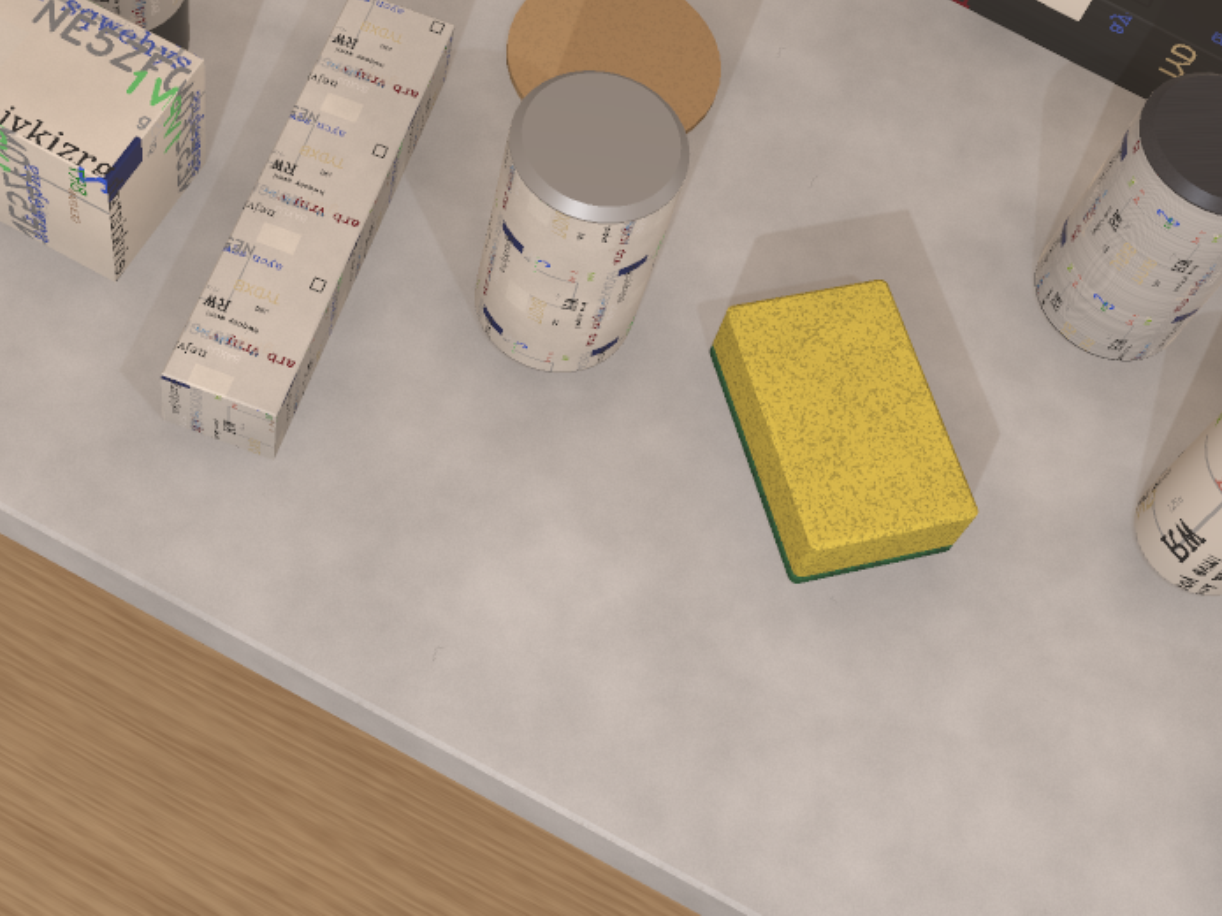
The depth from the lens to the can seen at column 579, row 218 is 712 mm.
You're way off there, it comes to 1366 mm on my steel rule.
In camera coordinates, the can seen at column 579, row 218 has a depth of 1366 mm.
